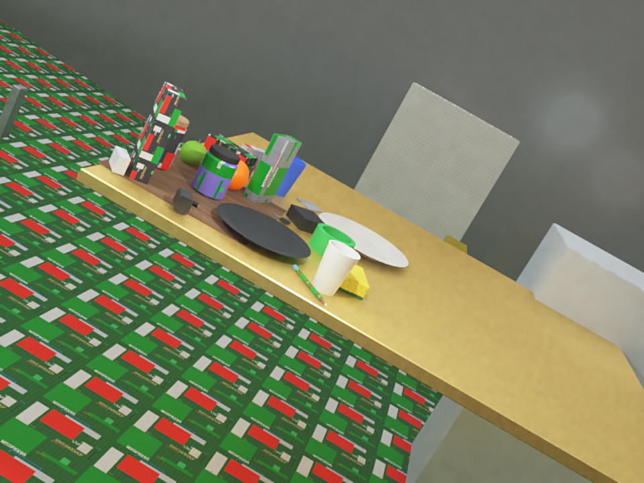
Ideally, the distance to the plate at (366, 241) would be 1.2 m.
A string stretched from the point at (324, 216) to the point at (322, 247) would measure 0.3 m.
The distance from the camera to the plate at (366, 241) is 2 m.
